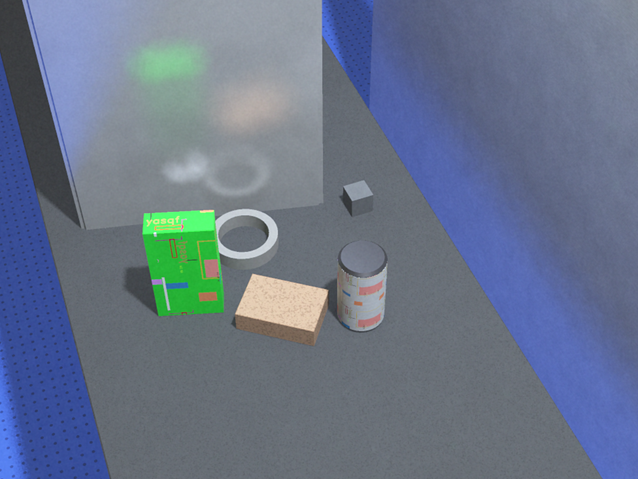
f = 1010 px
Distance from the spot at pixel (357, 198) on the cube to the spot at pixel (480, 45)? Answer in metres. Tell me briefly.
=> My estimate is 0.57 meters.
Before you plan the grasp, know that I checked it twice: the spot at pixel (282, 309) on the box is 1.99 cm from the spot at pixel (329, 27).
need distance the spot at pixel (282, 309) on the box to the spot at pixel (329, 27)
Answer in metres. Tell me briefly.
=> 1.99 cm can't be right. It looks like about 1.99 meters.
